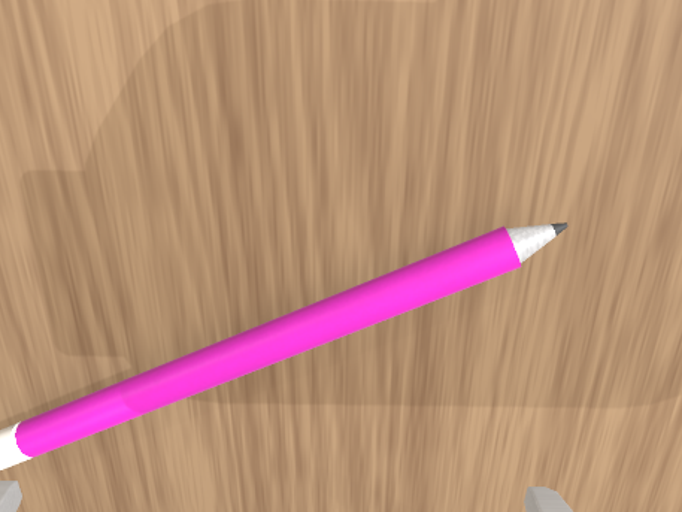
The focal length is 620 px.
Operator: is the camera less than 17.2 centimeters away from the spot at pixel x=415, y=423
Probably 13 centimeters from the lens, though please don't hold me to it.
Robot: Yes
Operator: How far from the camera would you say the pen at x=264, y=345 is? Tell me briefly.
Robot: 10.5 centimeters from the camera.
